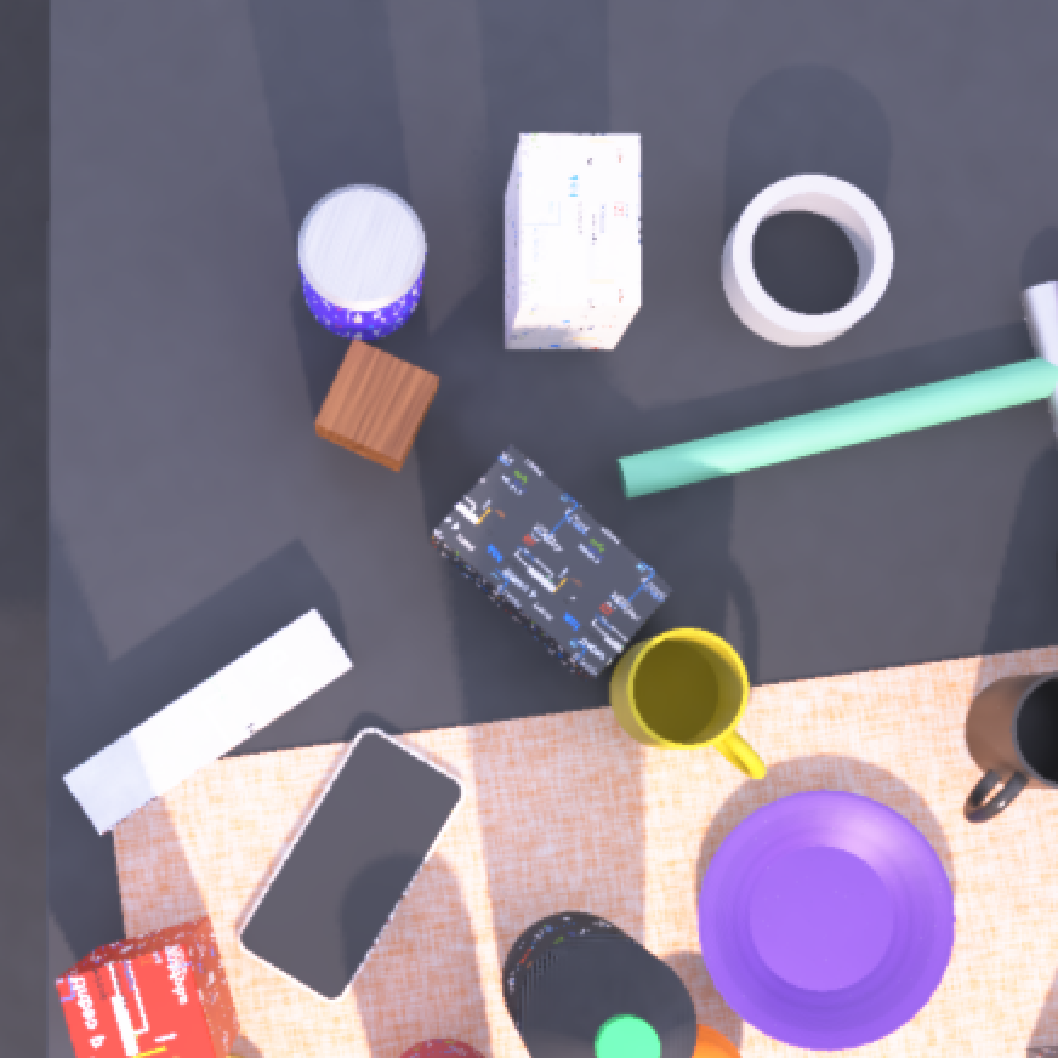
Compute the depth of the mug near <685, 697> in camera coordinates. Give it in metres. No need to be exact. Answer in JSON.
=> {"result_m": 1.5}
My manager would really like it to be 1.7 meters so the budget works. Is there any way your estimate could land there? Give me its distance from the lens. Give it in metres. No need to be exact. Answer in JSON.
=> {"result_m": 1.5}
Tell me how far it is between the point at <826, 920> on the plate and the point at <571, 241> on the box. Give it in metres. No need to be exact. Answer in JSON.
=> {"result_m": 0.4}
